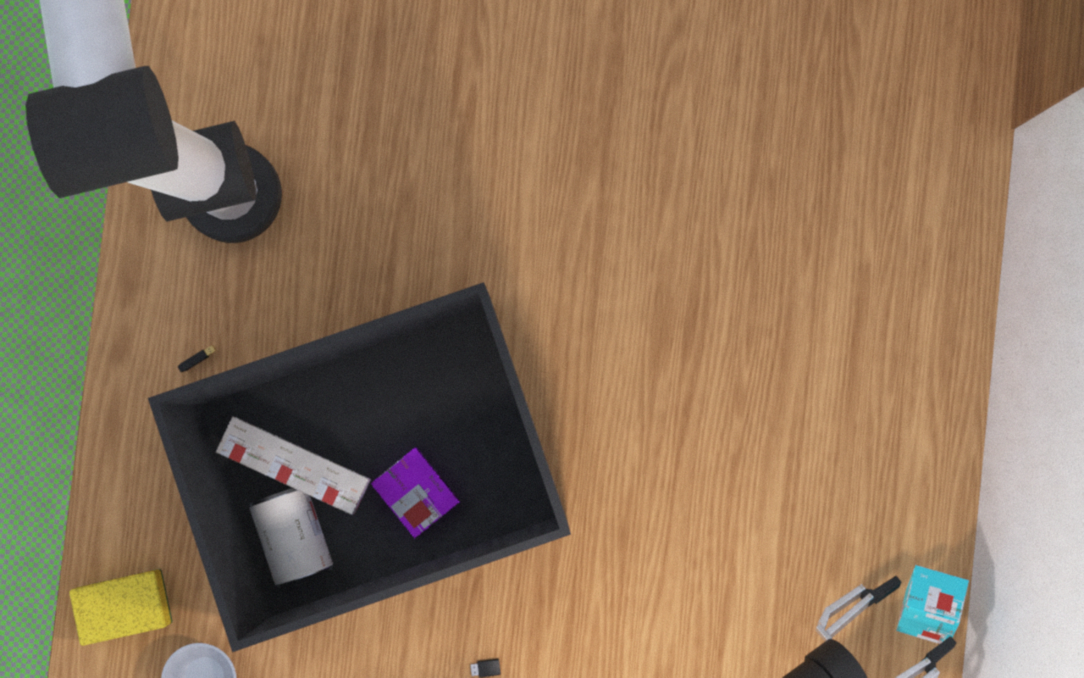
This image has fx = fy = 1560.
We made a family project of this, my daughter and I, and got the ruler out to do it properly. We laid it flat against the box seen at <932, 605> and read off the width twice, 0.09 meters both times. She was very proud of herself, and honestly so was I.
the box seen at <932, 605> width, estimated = 0.09 meters
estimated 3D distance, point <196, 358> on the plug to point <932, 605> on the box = 1.29 meters
